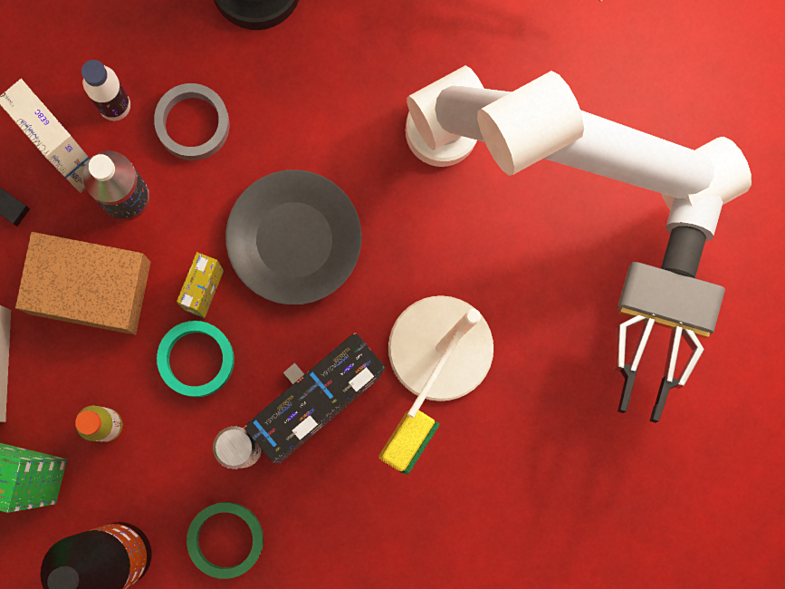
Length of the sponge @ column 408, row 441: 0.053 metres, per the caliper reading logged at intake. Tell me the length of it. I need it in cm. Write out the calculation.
True size: about 5.3 cm, as given
No estimate is needed, so the answer is 5.3 cm.
